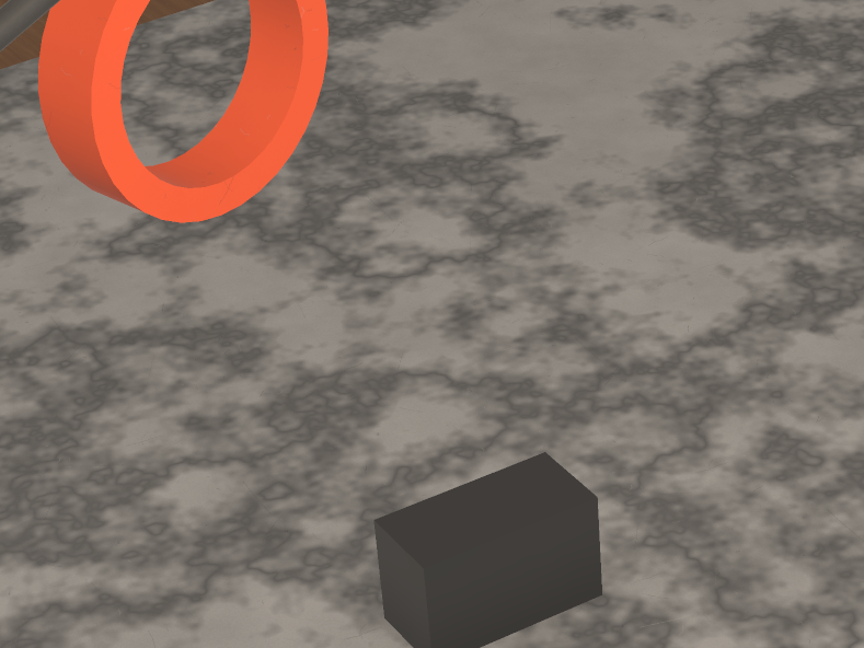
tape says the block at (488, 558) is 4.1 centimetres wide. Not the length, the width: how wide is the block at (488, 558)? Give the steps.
Real span = 4.1 cm (given)
So the width is 4.1 cm.
